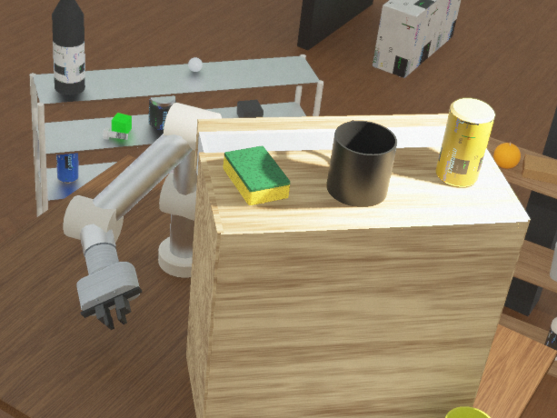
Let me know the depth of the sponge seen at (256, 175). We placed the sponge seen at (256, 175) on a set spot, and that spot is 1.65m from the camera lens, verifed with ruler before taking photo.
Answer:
1.65m
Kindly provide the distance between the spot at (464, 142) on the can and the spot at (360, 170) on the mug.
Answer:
Around 0.19m
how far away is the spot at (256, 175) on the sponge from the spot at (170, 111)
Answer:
Around 0.45m
